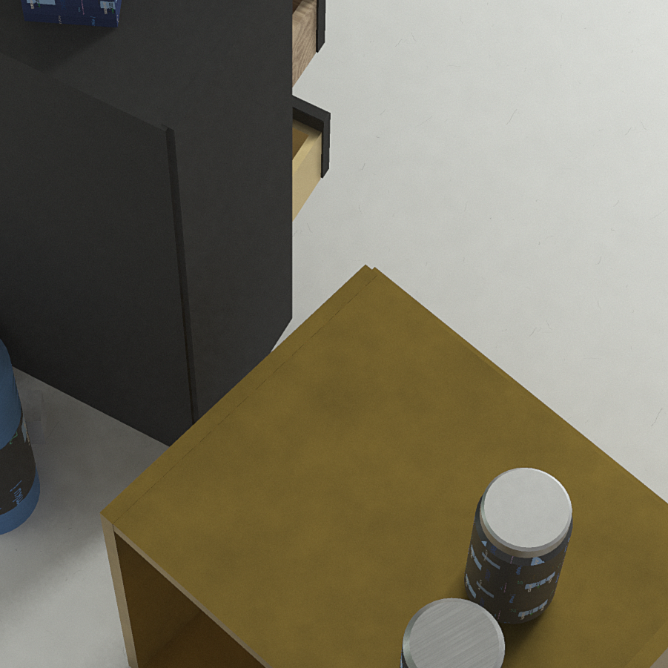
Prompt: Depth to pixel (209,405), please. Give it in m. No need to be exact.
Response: 1.9 meters

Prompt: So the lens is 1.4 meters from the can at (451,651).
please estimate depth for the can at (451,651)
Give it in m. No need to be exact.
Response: 1.4 meters

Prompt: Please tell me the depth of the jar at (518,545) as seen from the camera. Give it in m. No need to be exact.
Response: 1.4 meters

